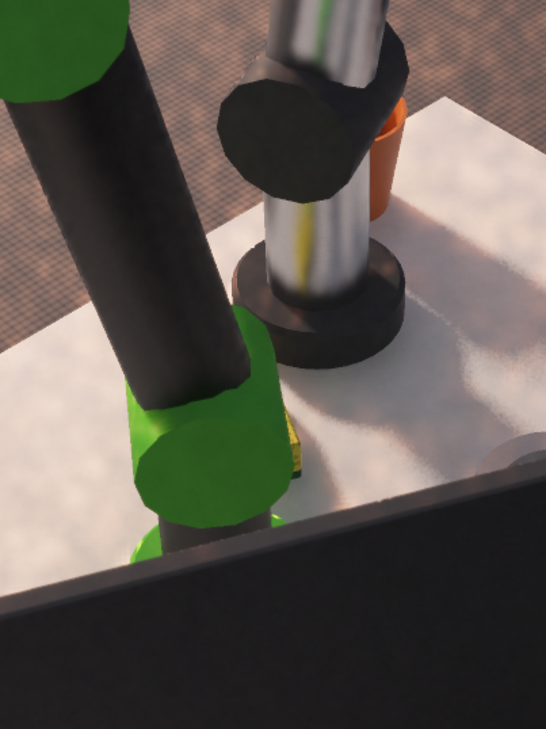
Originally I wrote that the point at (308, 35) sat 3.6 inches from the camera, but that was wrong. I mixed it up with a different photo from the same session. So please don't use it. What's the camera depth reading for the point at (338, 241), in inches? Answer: 46
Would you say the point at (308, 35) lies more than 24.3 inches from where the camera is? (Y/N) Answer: Y
